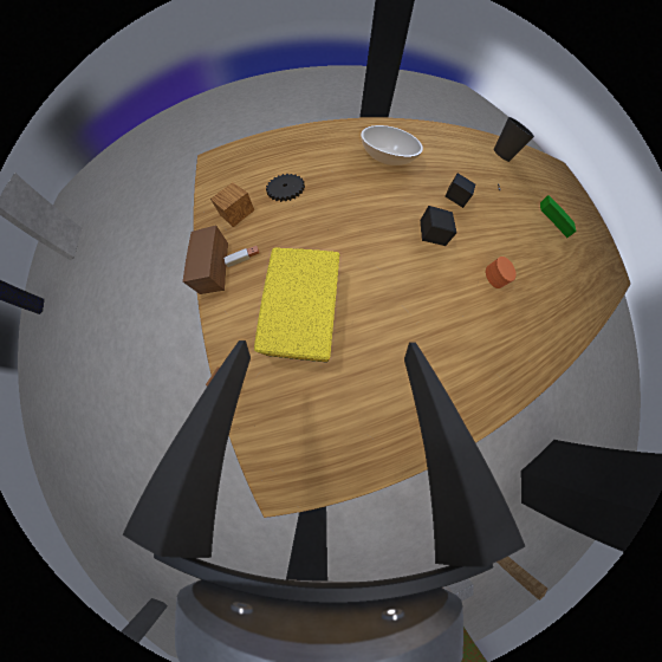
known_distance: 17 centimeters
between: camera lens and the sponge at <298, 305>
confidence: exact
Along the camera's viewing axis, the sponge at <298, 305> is 17 centimeters out.
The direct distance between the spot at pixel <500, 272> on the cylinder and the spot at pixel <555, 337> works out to 14.7 centimeters.
